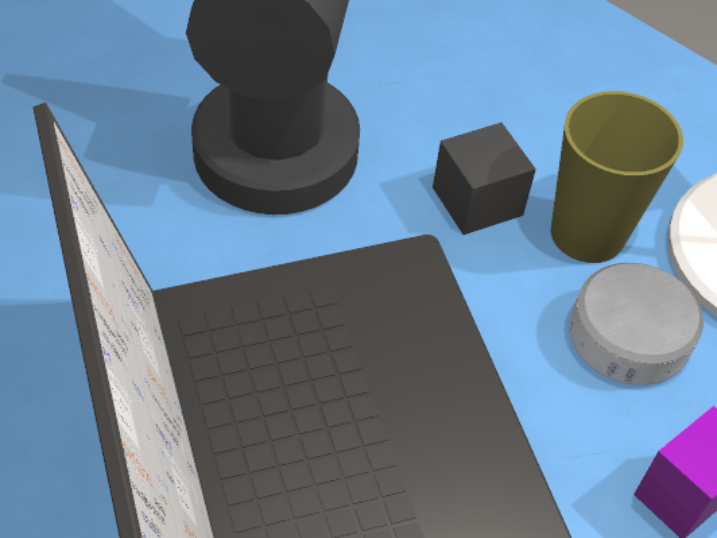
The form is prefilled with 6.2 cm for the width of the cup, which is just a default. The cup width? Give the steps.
Depth ≈ 77.4 cm
Endpoints: (561, 148), (650, 202)
Apparent span = √((650 - 561)² + (202 - 148)²) = 104 px
Focal length ≈ 1140 px
Physical span = depth × apparent span / focal length = 77.4 × 104 / 1140 = 7.1 cm
